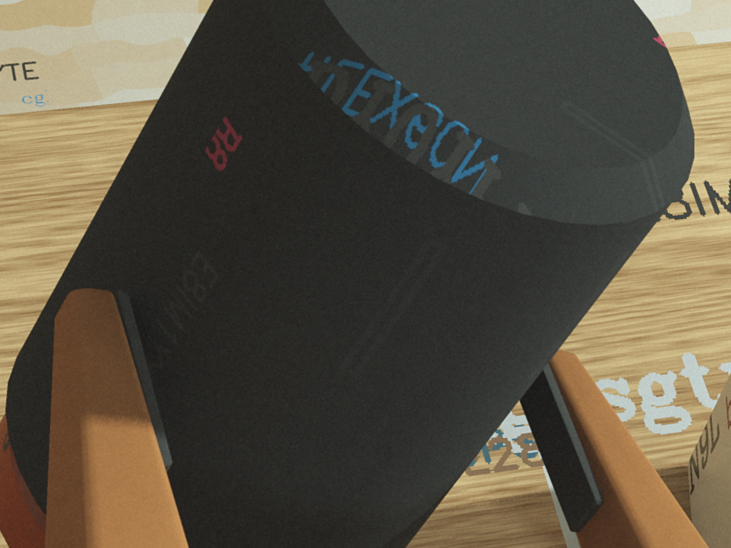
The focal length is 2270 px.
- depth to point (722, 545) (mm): 561
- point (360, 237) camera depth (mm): 340
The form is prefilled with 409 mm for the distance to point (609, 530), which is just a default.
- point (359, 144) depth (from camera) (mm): 332
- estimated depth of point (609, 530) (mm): 386
